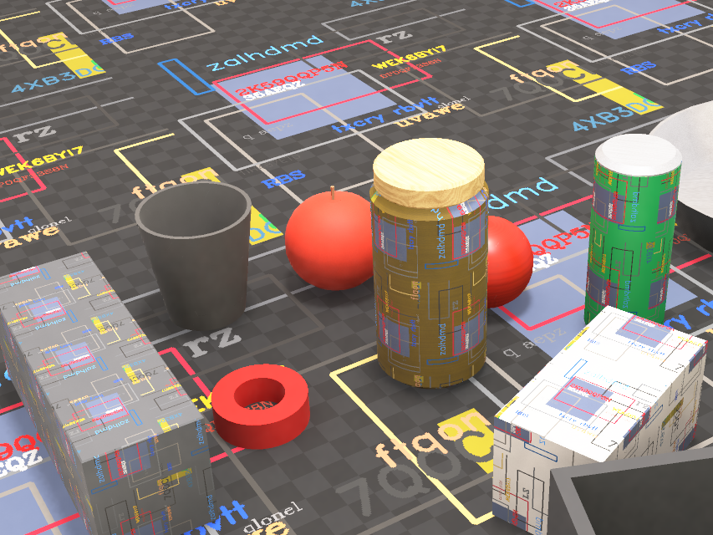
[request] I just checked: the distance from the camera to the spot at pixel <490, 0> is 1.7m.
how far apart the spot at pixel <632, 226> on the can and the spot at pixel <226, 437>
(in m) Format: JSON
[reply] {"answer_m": 0.356}
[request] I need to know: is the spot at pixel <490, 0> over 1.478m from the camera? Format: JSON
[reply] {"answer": true}
